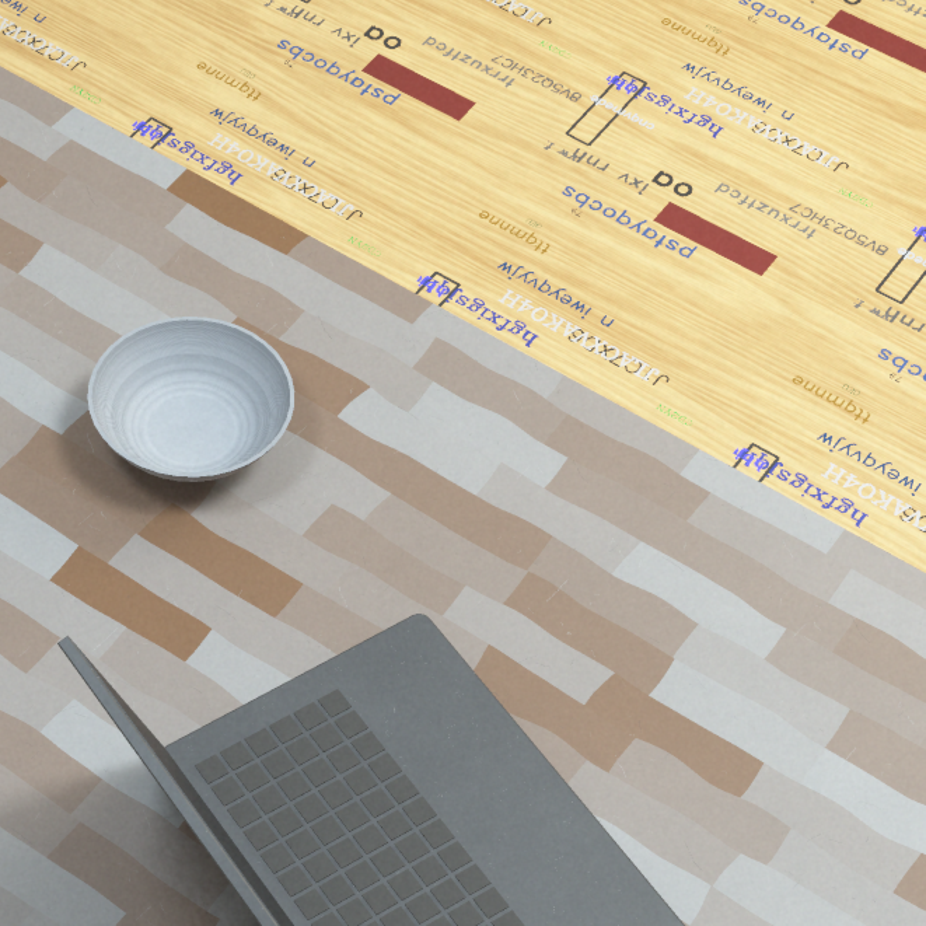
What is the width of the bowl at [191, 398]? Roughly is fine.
Somewhere near 14cm.
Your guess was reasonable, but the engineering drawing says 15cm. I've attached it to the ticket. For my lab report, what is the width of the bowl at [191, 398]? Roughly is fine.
15cm, as you mentioned.
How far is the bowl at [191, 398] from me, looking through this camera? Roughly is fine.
The depth is 213cm.
